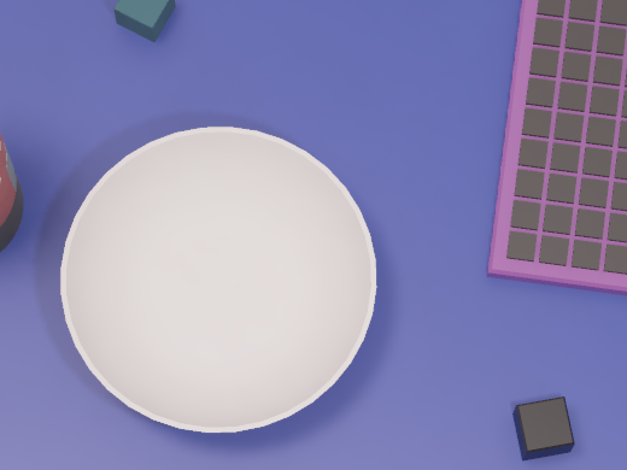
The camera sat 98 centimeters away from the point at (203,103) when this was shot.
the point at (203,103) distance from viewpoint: 98 centimeters
